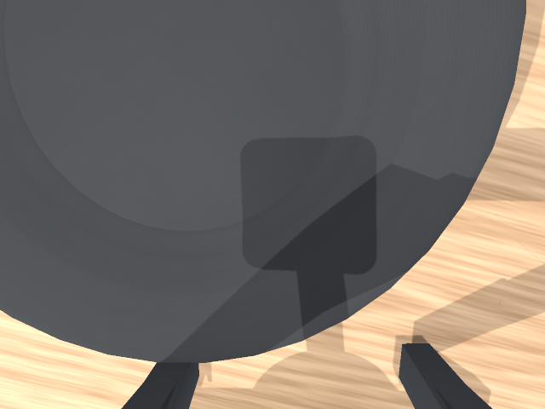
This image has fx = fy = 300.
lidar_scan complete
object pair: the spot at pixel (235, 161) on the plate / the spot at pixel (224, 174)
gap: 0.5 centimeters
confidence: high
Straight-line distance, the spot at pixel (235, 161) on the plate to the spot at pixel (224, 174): 0.5 centimeters.
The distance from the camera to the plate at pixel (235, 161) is 8.8 centimeters.
